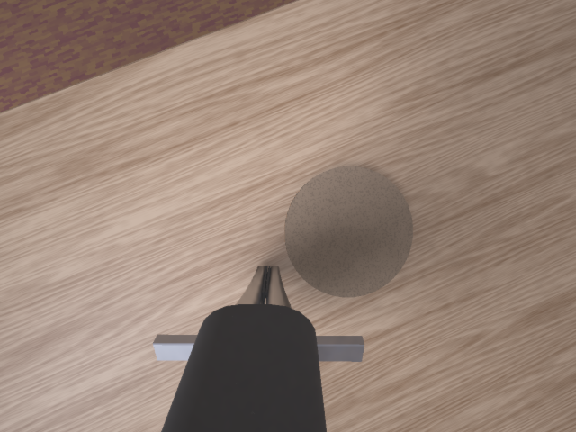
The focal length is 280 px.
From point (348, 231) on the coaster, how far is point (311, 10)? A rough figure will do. Roughly 15 cm
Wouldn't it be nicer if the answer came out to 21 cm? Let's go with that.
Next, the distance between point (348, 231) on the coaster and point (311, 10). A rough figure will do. Roughly 15 cm
